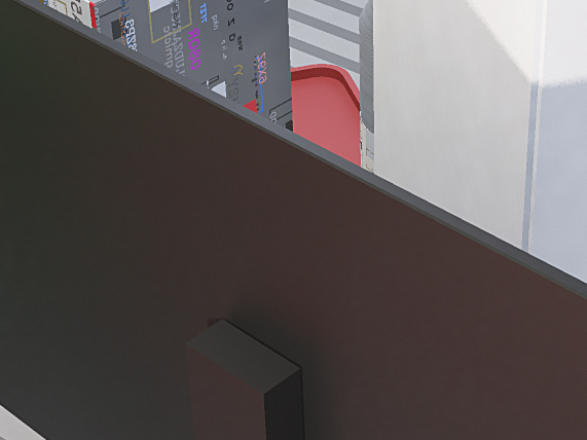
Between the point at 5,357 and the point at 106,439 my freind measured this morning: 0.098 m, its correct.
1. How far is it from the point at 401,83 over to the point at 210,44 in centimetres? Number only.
24.2
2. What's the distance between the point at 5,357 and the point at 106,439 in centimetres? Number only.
9.8
